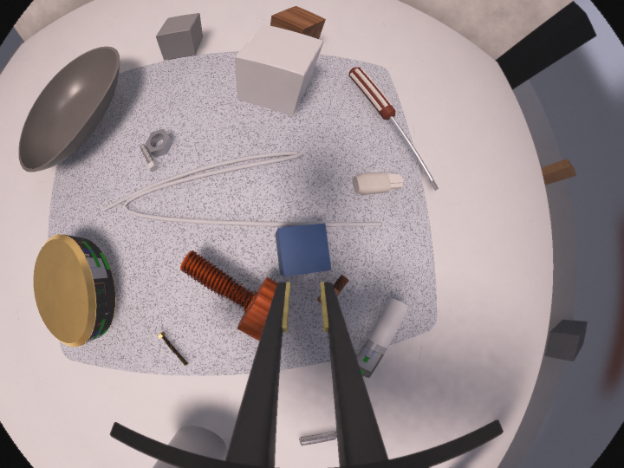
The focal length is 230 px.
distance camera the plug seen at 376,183 17.1 cm
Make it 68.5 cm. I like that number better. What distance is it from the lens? 17.1 cm
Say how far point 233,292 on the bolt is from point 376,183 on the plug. 13.1 cm
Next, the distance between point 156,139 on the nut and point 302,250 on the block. 14.9 cm
